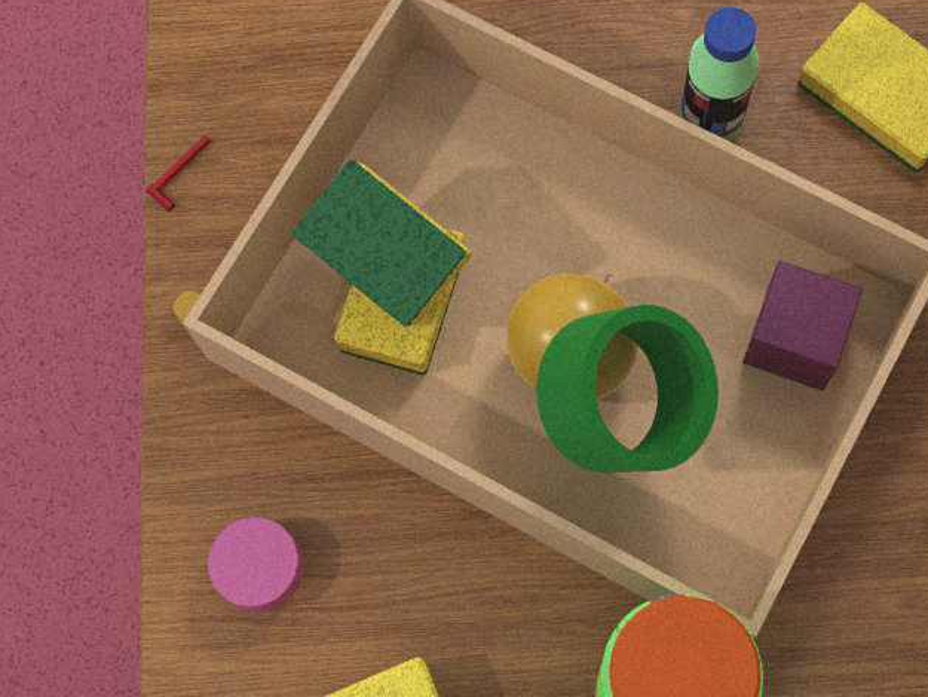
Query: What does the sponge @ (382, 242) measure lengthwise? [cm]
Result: 9.2 cm
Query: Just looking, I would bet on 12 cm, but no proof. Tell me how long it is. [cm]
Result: 9.2 cm
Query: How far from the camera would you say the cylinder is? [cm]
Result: 95.5 cm
